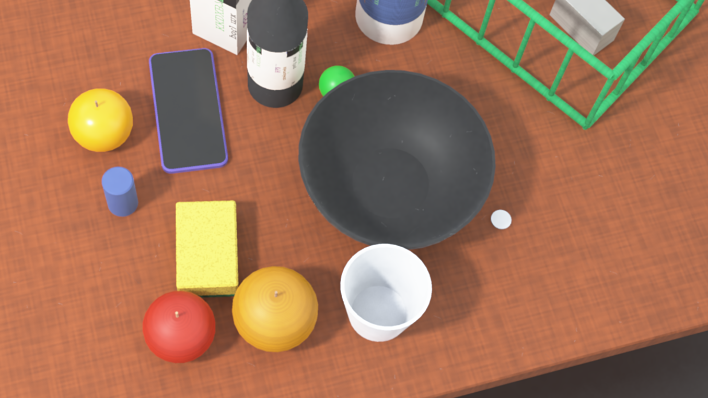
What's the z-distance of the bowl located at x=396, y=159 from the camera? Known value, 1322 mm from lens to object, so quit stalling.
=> 1322 mm.
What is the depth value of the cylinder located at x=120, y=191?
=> ~1223 mm.
